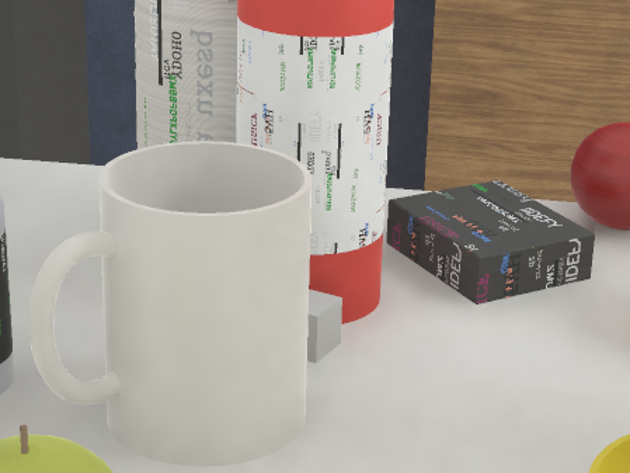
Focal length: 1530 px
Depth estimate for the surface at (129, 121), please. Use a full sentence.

The surface at (129, 121) is at a depth of 290.6 centimeters.

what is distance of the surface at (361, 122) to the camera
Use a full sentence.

The depth of the surface at (361, 122) is 73.7 centimeters.

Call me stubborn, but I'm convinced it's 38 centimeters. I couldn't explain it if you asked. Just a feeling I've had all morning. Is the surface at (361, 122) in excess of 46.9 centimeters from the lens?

yes

